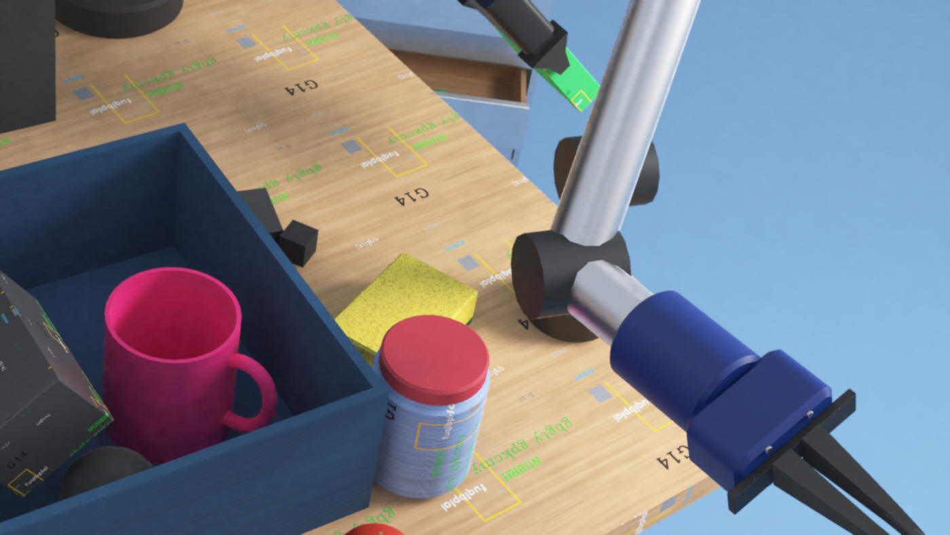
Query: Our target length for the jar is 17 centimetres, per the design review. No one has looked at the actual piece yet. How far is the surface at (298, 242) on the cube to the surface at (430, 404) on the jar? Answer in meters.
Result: 0.26
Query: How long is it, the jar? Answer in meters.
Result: 0.129
